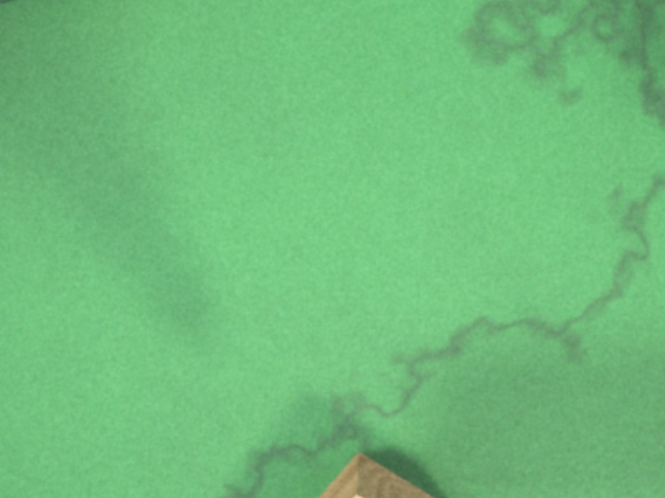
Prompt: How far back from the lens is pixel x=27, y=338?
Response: 16 cm

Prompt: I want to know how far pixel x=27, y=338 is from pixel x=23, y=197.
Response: 3.8 cm

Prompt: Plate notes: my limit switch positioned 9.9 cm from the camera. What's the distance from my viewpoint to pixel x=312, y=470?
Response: 16.4 cm

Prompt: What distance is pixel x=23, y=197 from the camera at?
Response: 15.1 cm

